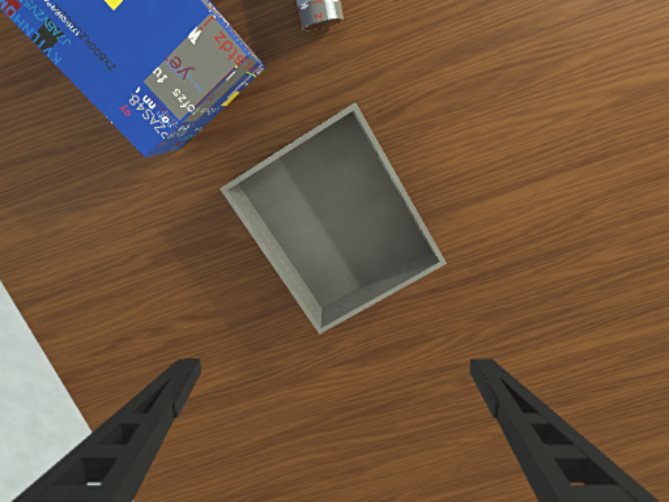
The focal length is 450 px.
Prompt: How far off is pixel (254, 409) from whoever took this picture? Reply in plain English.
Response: It's roughly 47 cm from the lens.

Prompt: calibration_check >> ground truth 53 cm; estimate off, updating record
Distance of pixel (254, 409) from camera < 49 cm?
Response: nope

